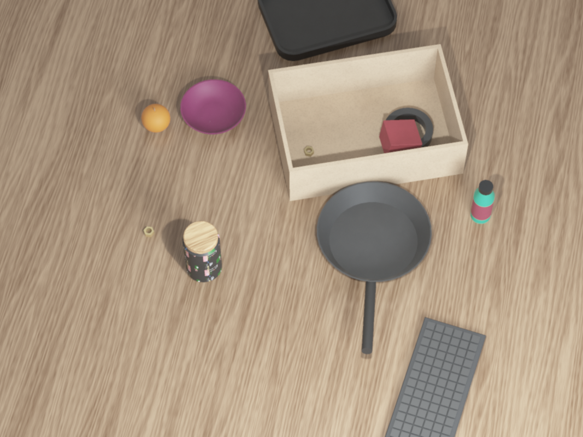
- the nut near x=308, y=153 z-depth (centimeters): 348
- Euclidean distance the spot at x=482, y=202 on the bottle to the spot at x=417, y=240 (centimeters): 16
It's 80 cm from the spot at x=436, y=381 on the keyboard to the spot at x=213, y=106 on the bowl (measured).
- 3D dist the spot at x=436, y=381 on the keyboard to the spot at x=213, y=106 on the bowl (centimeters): 80
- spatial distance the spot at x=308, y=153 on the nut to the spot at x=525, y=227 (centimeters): 49
